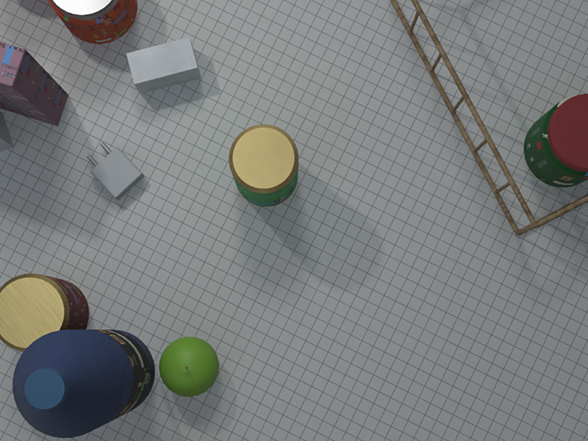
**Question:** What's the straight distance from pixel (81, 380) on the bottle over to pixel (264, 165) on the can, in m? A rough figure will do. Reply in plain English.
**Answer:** Somewhere around 0.28 metres.

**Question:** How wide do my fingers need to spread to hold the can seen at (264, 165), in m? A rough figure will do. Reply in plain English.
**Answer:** 0.06 metres

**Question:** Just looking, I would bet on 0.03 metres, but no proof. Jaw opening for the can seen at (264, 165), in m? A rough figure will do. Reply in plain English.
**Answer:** I'd put it at 0.06 metres.

